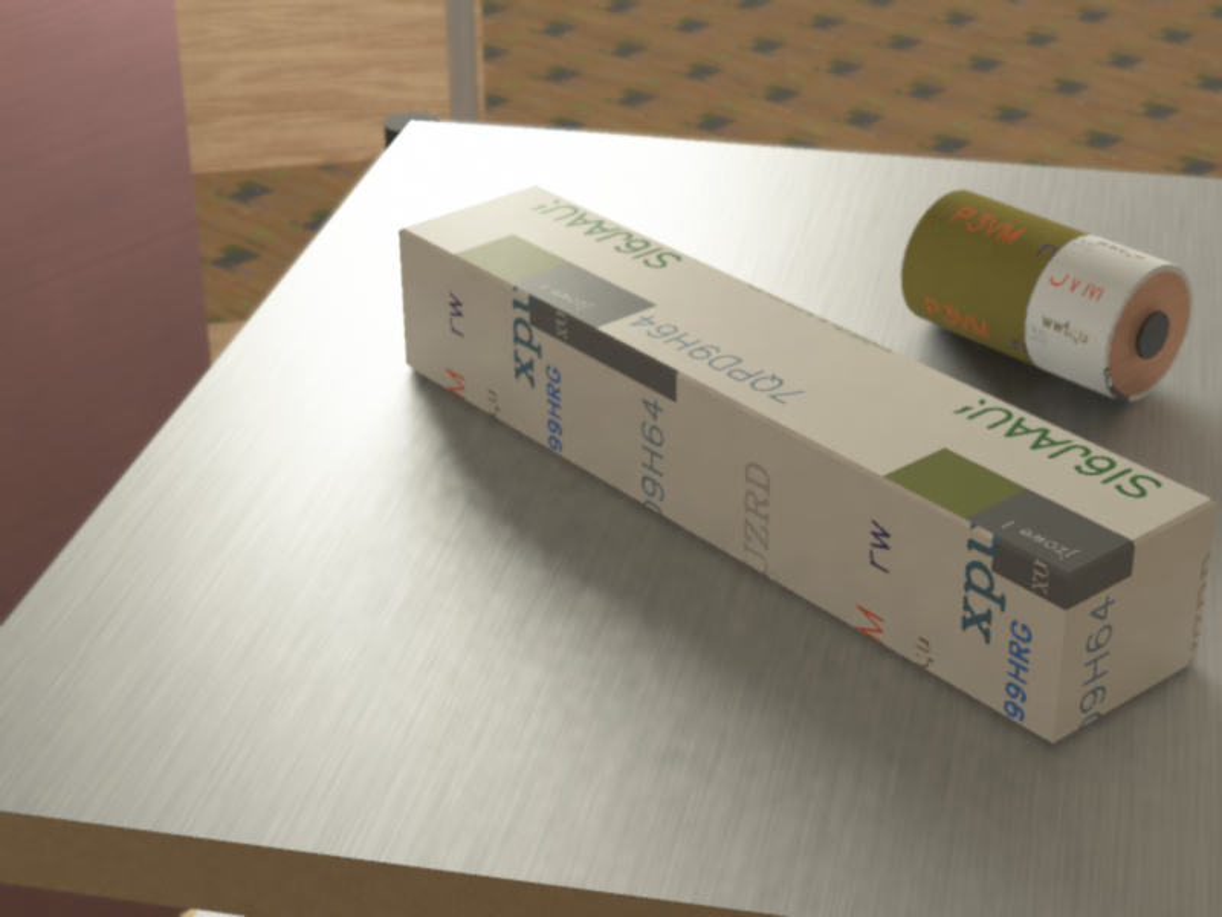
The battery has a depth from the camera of 21.1 inches.
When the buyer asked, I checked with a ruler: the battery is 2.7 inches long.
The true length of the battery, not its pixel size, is 2.7 inches.
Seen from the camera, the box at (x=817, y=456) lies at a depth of 17.9 inches.
